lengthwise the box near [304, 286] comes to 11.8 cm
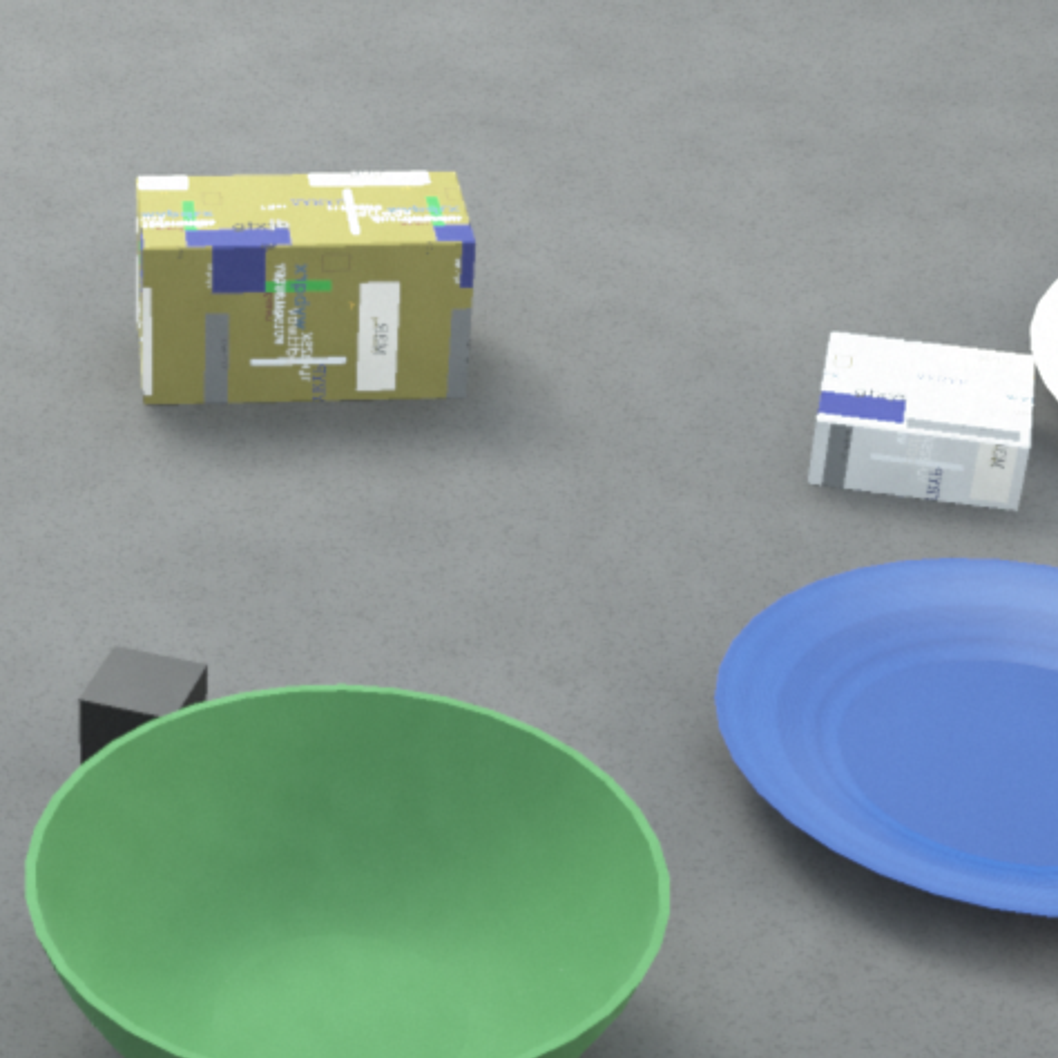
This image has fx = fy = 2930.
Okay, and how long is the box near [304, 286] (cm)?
I'll go with the given 11.8 cm.
